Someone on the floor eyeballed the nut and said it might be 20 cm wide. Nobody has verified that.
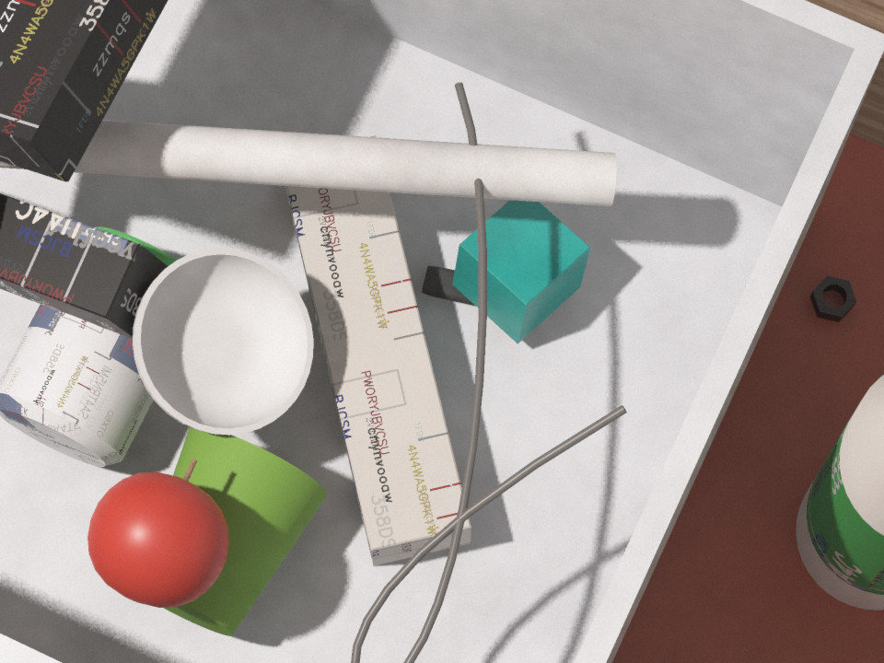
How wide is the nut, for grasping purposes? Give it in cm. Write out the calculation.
Depth: about 132.9 cm
Endpoints: (811, 293), (854, 303)
Size in the image = sqrt((854 - 811)^2 + (303 - 293)^2) = 44 px
Focal length: about 2680 px
Physical size = depth * size in the image / focal length = 132.9 * 44 / 2680 = 2.2 cm
